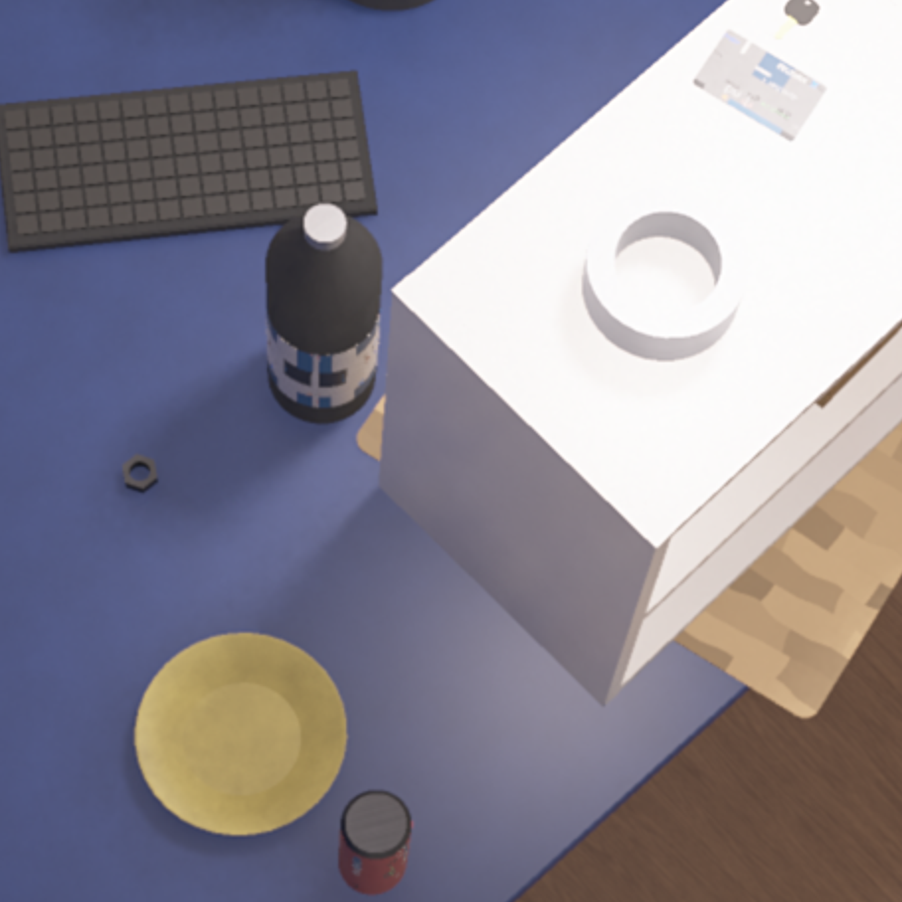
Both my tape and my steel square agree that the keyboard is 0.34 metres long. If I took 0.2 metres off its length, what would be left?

0.14 metres.

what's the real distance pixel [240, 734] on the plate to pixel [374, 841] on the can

Roughly 0.23 metres.

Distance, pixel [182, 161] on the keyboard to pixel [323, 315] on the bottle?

Roughly 0.38 metres.

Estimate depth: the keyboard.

Roughly 3.11 metres.

